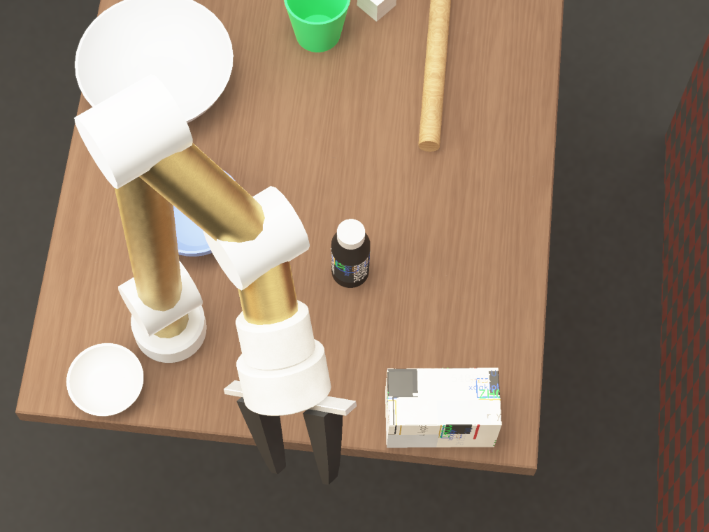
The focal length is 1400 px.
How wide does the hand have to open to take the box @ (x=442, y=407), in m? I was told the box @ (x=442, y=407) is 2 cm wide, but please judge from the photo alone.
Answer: In reality, the box @ (x=442, y=407) is 0.12 metres wide.
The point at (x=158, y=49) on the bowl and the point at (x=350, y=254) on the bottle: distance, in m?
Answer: The distance from the point at (x=158, y=49) on the bowl to the point at (x=350, y=254) on the bottle is 0.4 metres.
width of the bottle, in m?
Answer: Edge to edge, the bottle spans 0.04 metres.
